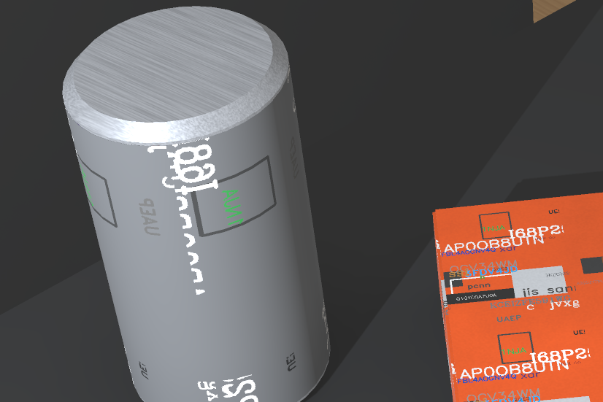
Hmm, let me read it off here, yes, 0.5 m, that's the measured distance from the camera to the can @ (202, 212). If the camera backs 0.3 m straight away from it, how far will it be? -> Going by the figure you gave, it's 0.8 m.
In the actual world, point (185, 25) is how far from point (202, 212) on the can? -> Straight line: 0.059 m.
